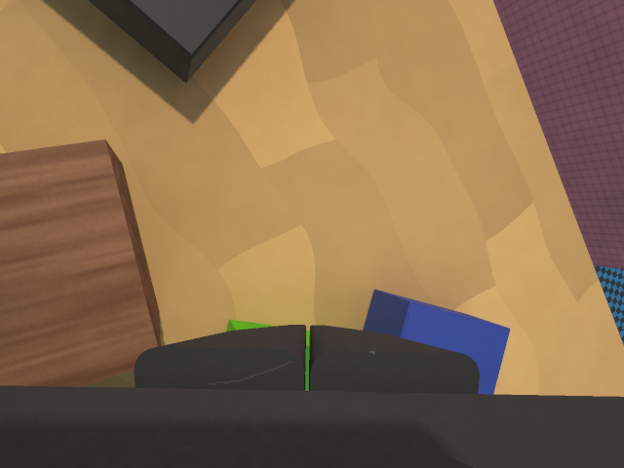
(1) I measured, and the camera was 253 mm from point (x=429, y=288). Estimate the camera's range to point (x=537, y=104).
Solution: That's 793 mm.
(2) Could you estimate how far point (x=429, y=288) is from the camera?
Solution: 253 mm, going by the figure you gave.
